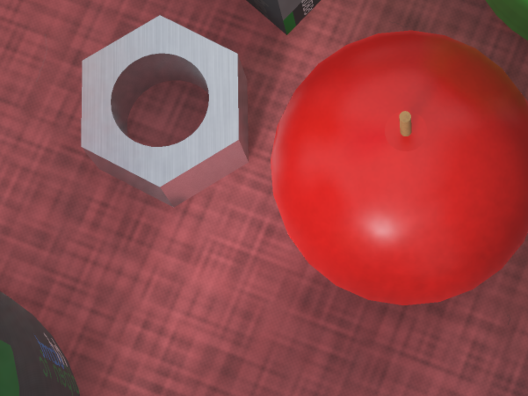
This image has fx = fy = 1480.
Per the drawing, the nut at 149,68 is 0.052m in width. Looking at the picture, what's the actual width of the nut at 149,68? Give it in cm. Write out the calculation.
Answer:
Real size = 5.2 cm (from the question)
Answer: 5.2 cm
